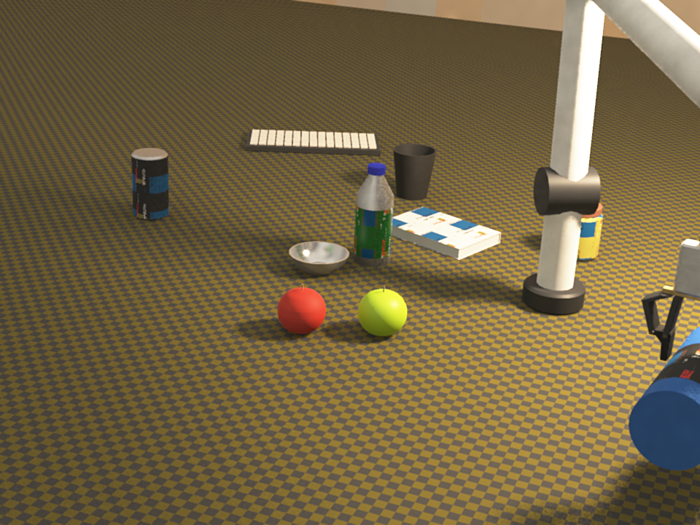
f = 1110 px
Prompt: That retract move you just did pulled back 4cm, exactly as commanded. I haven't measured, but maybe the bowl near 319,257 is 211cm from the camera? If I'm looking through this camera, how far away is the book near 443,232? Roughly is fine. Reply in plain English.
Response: The depth of the book near 443,232 is 200cm.

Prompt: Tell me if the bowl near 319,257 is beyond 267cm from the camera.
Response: No.

